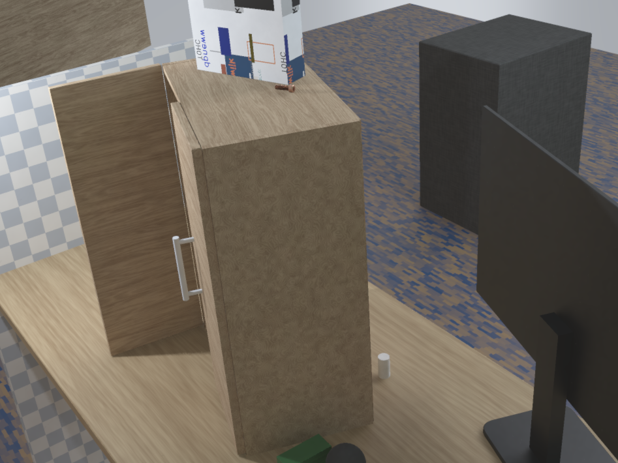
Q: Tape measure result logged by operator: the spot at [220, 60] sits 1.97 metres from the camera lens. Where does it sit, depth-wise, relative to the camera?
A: 1.97 metres.
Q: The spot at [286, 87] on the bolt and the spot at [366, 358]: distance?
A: 0.65 metres.
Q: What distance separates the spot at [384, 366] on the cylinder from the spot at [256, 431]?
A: 0.4 metres.
